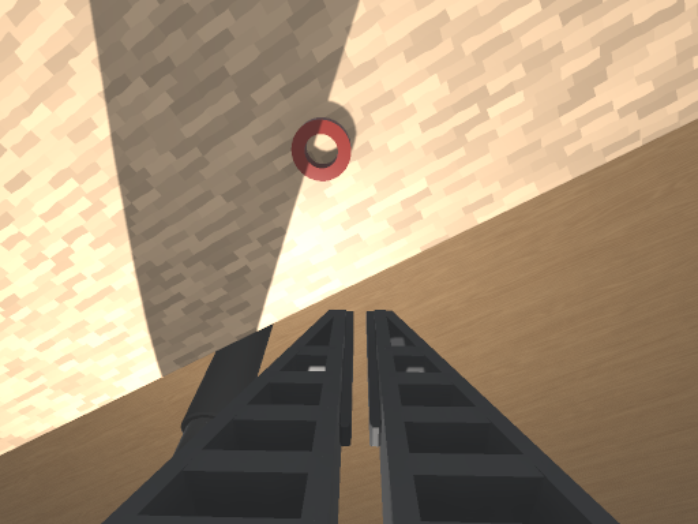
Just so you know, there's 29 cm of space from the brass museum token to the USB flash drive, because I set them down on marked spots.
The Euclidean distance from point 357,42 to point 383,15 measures 2.9 cm.
